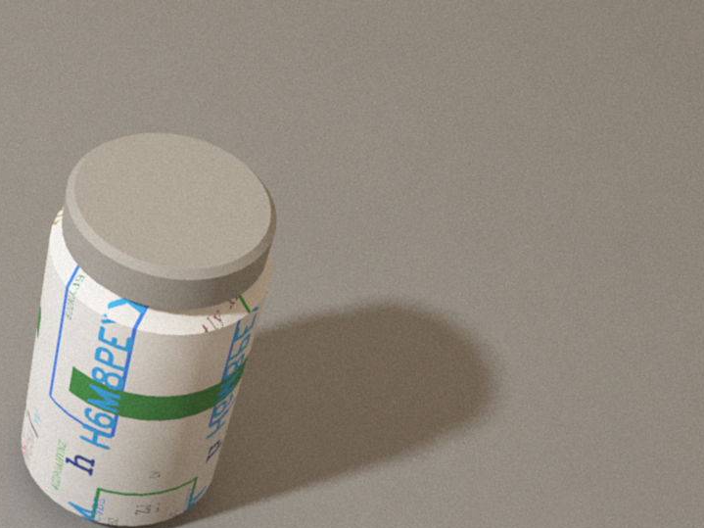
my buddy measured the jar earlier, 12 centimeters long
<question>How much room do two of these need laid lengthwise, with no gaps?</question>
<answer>24 centimeters</answer>
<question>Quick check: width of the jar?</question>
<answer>around 6 centimeters</answer>
